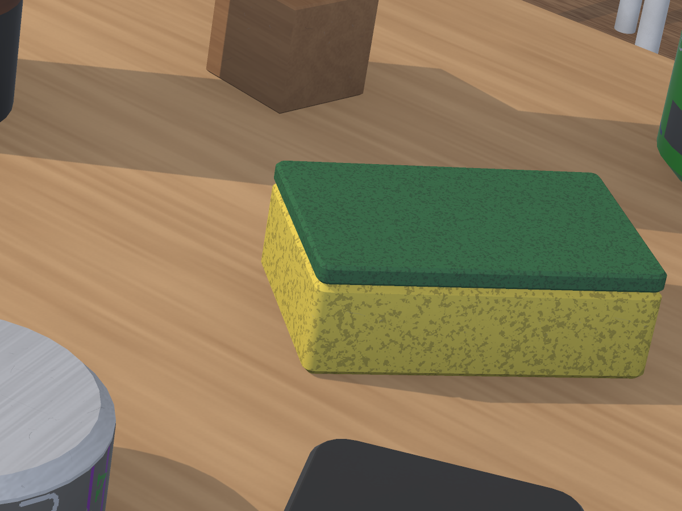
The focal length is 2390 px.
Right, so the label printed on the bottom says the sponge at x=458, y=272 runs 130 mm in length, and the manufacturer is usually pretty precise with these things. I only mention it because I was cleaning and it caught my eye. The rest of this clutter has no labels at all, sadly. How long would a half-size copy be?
65 mm
